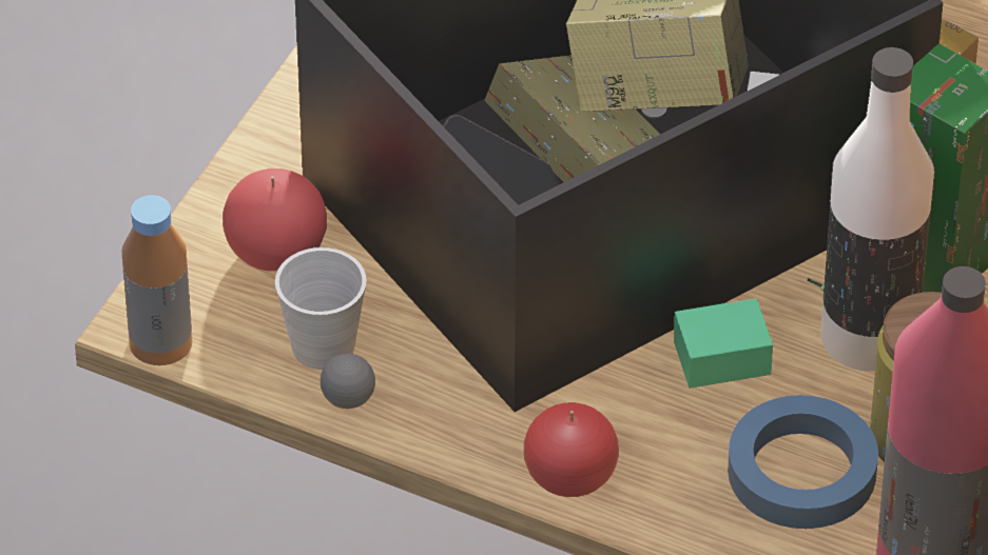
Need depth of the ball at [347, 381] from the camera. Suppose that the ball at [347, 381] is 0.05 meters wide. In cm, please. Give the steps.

Actual size ≈ 5.0 cm (your figure)
Edge pixels: (320, 381), (374, 381)
Size in the image = 374 - 320 = 54 px
Focal length ≈ 4790 px
Distance = focal length × actual size / size in the image = 4790 × 5.0 / 54 = 443.5 cm
